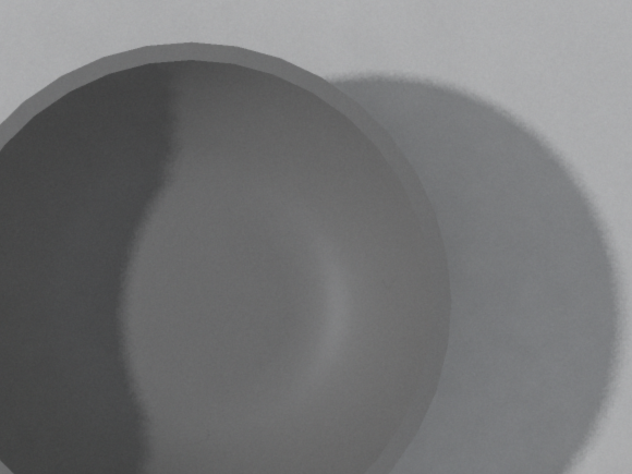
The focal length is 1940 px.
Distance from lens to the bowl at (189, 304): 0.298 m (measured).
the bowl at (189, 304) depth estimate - 0.298 m
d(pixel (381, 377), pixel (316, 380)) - 0.013 m
